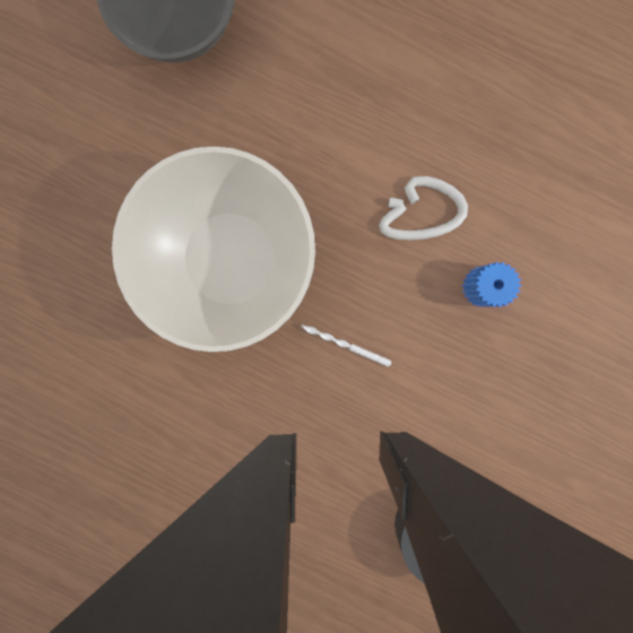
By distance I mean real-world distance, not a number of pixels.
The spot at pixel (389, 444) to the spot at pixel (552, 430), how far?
approx. 206 millimetres
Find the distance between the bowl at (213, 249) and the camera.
approx. 219 millimetres
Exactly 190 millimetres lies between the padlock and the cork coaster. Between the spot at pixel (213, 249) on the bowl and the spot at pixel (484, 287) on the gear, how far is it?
approx. 177 millimetres
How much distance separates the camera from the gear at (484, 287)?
approx. 200 millimetres
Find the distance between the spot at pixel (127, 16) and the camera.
approx. 208 millimetres
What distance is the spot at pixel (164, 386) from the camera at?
approx. 226 millimetres
